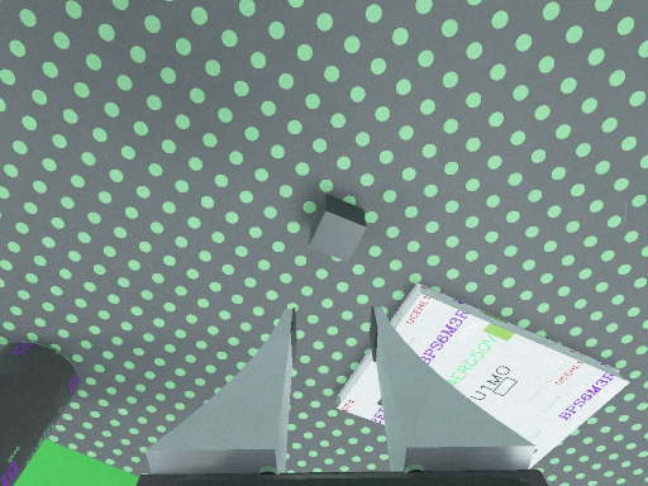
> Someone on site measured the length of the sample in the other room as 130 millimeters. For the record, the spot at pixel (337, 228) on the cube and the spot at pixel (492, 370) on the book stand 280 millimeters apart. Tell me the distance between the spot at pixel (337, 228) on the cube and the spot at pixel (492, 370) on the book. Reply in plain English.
No need to estimate: it's 280 millimeters.
